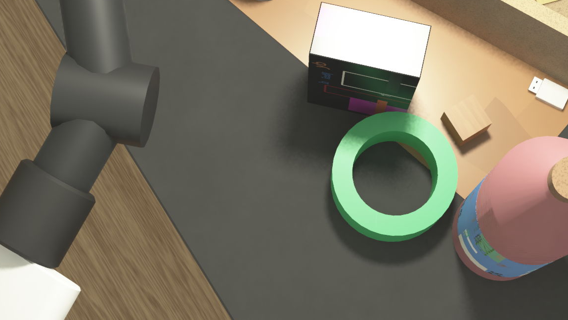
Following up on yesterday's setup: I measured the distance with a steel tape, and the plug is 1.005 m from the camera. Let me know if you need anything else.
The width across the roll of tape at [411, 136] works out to 0.096 m.
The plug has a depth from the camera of 1.005 m.
